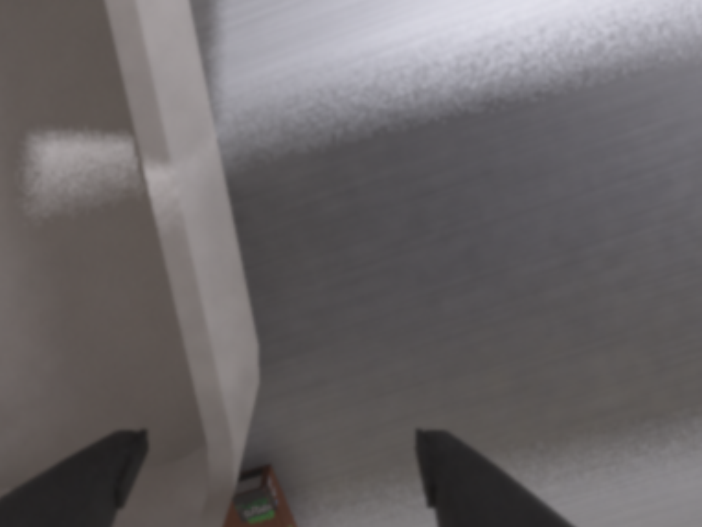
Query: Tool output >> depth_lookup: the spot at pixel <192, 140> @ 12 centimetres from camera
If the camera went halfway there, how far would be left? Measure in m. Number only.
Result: 0.06
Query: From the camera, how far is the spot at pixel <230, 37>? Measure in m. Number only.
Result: 0.137
